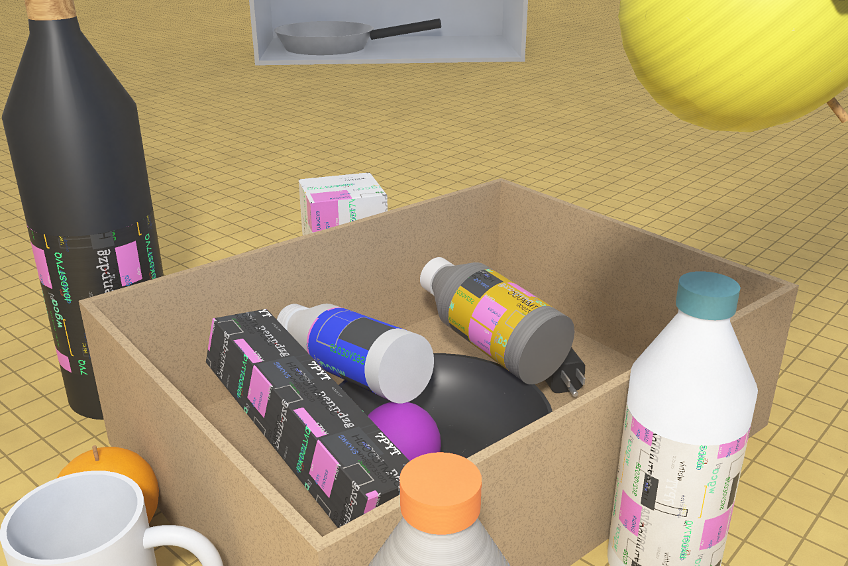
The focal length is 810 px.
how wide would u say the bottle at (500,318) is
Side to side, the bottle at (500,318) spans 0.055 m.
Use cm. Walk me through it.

True size = 5.5 cm (from the question)
Answer: 5.5 cm
